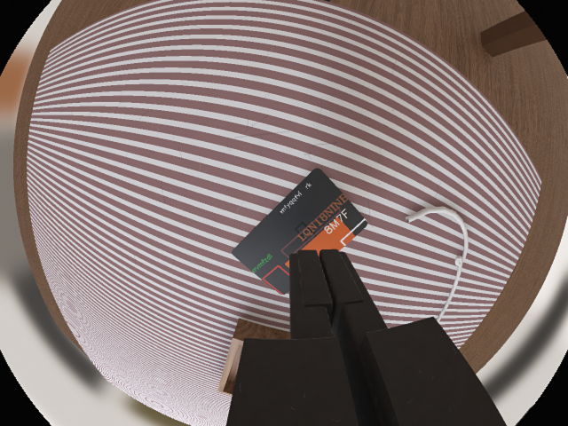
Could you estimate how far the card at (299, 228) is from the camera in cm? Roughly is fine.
13 centimeters
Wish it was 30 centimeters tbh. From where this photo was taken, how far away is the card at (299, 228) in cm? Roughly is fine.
13 centimeters
